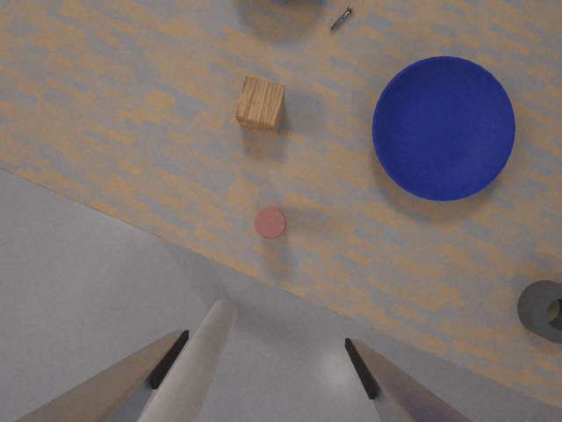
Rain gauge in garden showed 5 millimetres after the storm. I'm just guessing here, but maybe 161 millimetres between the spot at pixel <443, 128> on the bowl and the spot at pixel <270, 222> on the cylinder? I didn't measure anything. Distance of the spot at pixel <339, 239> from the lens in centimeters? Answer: ~30.9 centimeters
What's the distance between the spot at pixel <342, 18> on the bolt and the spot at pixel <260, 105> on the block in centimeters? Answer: ~13.4 centimeters
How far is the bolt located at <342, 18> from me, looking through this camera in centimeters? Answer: ~29.9 centimeters
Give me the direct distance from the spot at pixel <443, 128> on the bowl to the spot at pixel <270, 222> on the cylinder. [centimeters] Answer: ~20.9 centimeters
